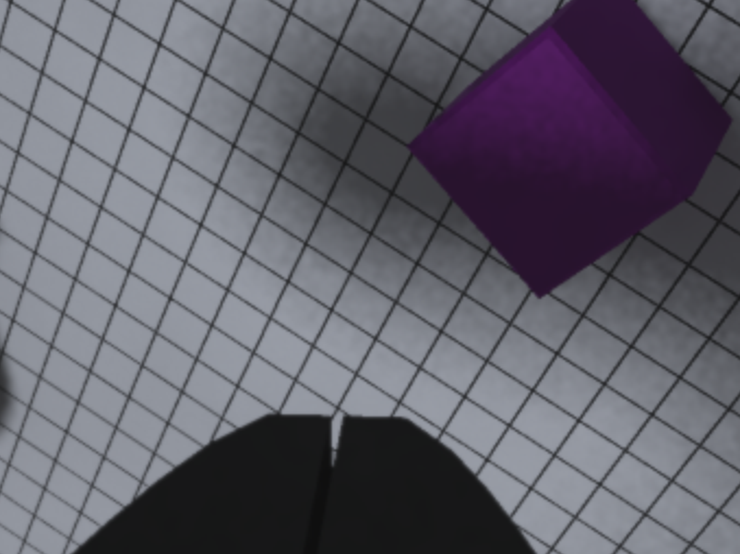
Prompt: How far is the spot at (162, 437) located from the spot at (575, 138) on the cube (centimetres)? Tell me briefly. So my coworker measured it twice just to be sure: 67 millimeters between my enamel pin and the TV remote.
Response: About 11.7 cm.

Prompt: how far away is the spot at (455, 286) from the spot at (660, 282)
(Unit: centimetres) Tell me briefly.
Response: Roughly 3.2 cm.

